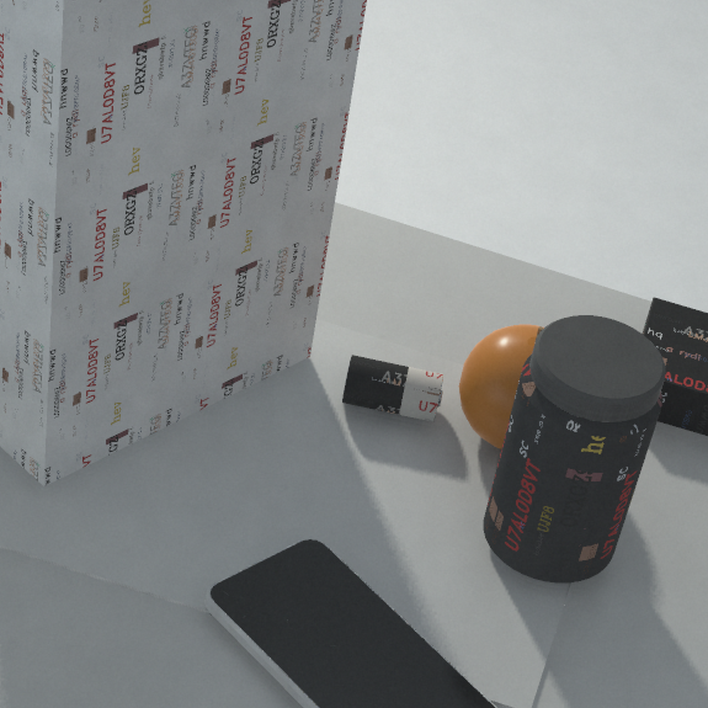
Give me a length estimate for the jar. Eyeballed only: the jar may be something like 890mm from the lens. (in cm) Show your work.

Depth: about 97.1 cm
Edge pixels: (542, 579), (609, 319)
Size in the image = sqrt((609 - 542)^2 + (579 - 319)^2) = 268 px
Focal length: about 1990 px
Physical size = depth * size in the image / focal length = 97.1 * 268 / 1990 = 13.1 cm
